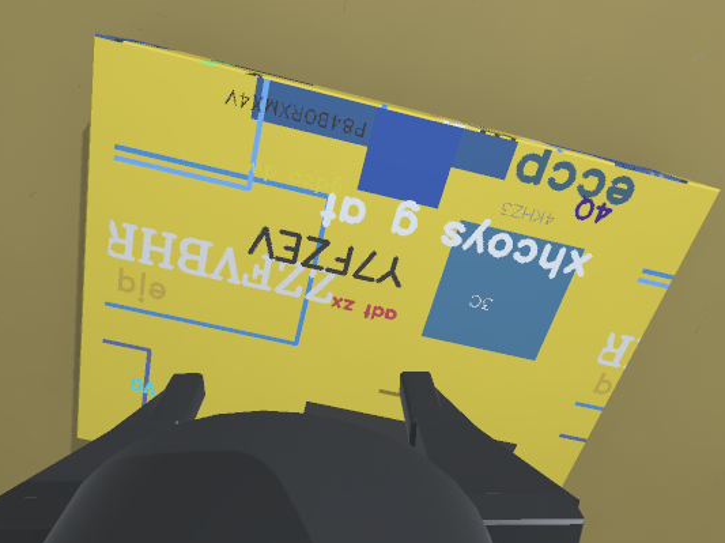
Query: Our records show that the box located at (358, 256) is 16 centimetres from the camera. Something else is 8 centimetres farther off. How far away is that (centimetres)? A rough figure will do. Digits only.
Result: 24
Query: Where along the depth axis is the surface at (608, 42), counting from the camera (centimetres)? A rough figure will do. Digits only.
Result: 16
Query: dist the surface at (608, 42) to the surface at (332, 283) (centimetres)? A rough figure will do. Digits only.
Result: 13
